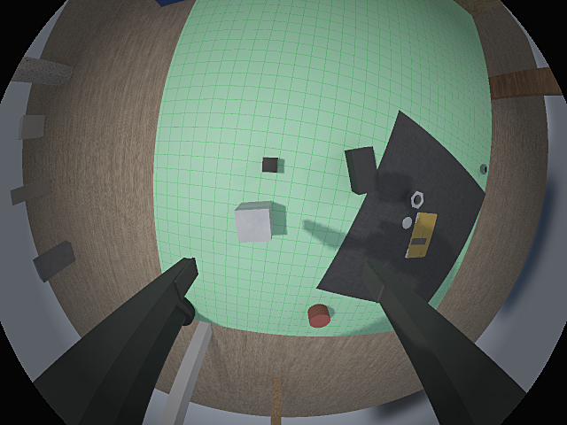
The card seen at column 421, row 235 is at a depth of 0.272m.
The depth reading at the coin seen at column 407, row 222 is 0.264m.
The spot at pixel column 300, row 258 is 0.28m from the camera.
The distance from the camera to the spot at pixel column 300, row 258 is 0.28m.
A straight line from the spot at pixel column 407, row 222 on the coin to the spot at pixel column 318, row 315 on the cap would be 0.213m long.
